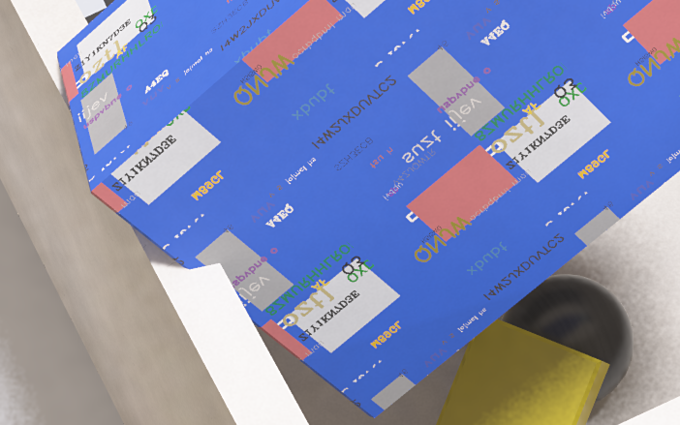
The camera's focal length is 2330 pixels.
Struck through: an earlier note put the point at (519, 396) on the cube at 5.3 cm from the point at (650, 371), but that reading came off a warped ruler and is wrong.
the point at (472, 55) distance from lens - 51.2 cm
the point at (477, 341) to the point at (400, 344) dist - 8.4 cm
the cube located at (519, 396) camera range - 63.1 cm
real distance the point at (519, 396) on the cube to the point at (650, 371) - 8.4 cm
